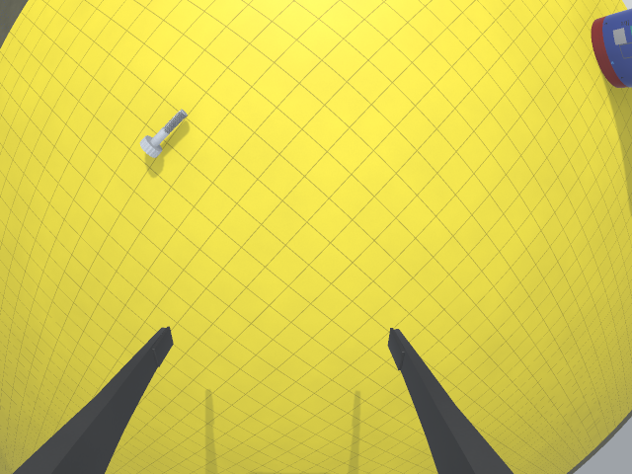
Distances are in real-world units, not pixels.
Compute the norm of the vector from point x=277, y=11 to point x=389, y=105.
3.5 inches.
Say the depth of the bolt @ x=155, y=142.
6.3 inches.
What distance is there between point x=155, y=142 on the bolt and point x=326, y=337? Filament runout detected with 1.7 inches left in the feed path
6.7 inches.
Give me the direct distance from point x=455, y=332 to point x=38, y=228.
13.5 inches.
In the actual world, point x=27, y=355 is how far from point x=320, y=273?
12.9 inches.
